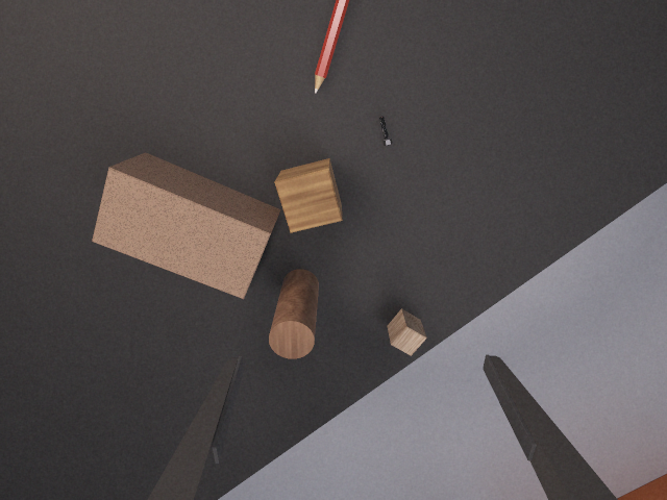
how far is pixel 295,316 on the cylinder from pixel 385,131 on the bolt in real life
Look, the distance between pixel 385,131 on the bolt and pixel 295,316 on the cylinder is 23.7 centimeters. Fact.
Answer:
23.7 centimeters
